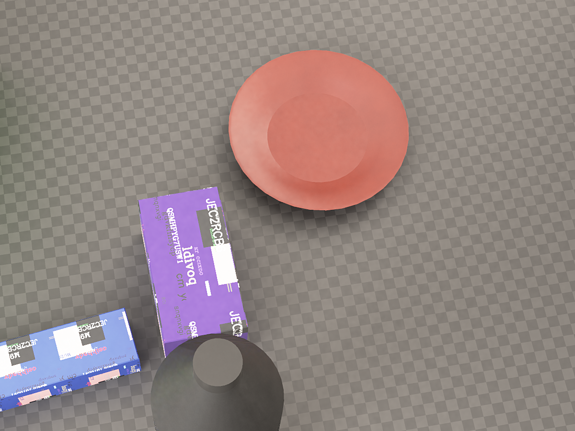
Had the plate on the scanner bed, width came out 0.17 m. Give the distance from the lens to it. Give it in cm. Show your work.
Real size = 17.0 cm (from the question)
Edges: (228, 130), (408, 130)
Apparent size = 408 - 228 = 180 px
Focal length ~ 1230 px
Depth = focal length * real size / apparent size = 1230 * 17.0 / 180 = 116.2 cm
